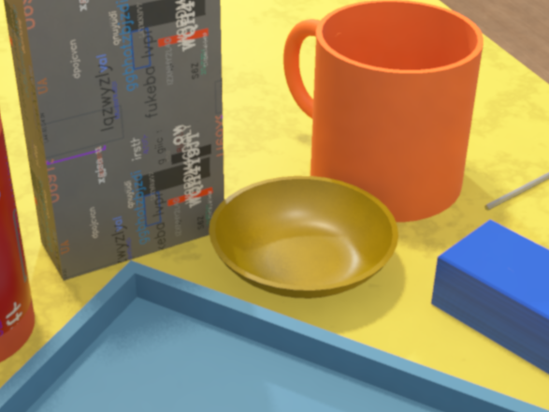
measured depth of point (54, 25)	42.3 centimeters
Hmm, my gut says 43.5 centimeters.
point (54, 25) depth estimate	42.3 centimeters
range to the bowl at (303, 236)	52.5 centimeters
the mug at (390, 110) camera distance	50.3 centimeters
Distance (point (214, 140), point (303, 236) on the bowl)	7.2 centimeters
